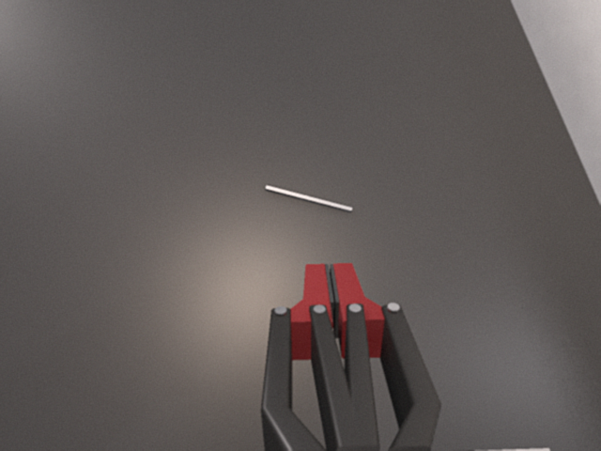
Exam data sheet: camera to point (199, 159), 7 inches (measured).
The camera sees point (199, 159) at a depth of 7 inches.
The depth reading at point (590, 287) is 8 inches.
